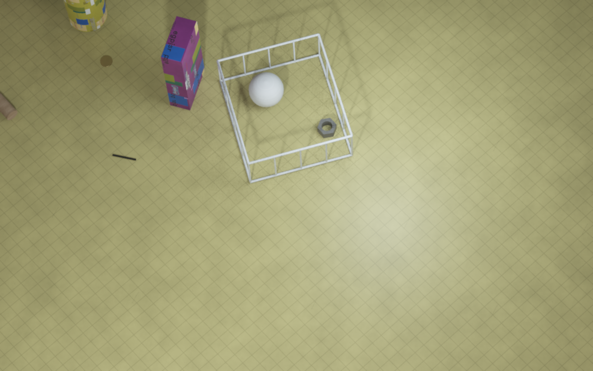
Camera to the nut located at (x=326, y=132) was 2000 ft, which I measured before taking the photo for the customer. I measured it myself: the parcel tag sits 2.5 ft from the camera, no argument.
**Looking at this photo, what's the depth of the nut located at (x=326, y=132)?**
Roughly 12 ft. The 2000 ft figure must have the wrong number or unit.

